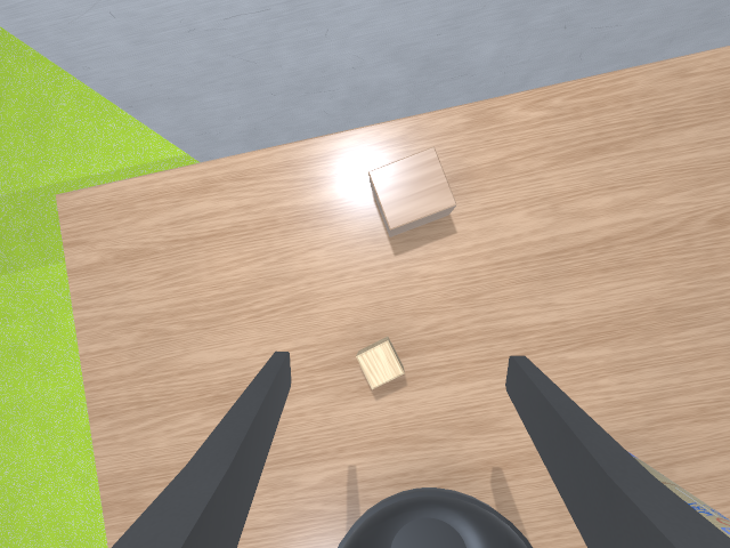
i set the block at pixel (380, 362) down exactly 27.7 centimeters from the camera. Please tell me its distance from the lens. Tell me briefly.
Using the given value, 27.7 centimeters.

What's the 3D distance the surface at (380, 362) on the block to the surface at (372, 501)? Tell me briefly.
12.3 centimeters

